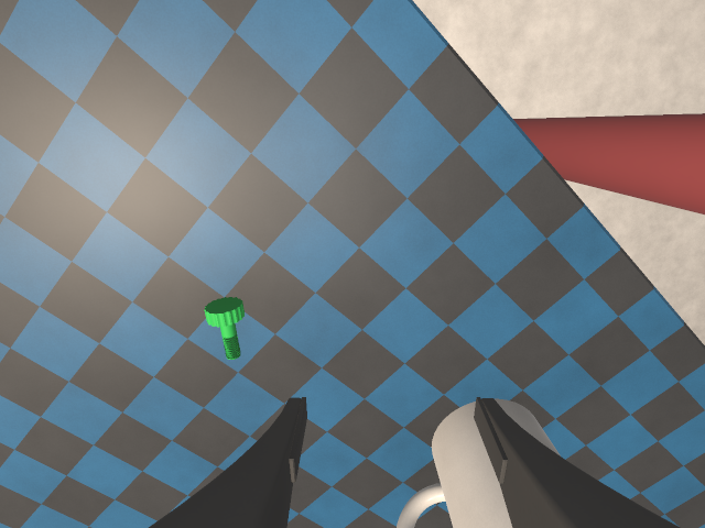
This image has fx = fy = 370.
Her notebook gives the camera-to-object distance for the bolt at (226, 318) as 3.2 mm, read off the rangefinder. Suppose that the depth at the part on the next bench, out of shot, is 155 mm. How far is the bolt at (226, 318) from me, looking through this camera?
3.2 mm can't be right. It looks like about 184 mm.
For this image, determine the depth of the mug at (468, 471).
197 mm.
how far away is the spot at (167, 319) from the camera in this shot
203 mm.
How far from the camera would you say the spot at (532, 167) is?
180 mm.
